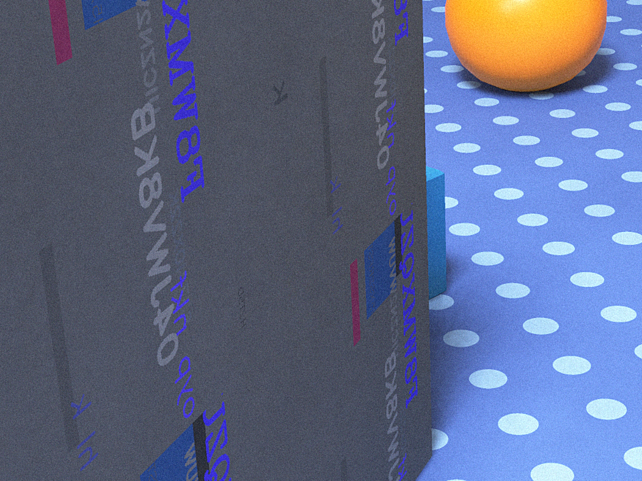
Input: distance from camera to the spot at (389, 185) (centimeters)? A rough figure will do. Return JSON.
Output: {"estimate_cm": 30}
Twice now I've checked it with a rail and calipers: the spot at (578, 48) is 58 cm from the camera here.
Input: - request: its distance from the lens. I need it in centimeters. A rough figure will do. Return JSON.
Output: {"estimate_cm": 58}
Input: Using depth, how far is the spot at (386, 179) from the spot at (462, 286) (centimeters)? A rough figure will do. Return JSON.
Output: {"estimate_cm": 15}
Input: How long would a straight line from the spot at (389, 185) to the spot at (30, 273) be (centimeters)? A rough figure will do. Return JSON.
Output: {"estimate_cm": 13}
